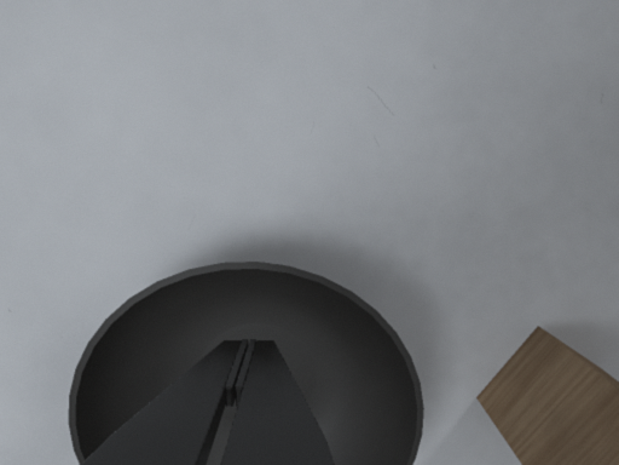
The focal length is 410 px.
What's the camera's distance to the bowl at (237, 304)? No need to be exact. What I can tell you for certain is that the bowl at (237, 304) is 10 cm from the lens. 10 cm
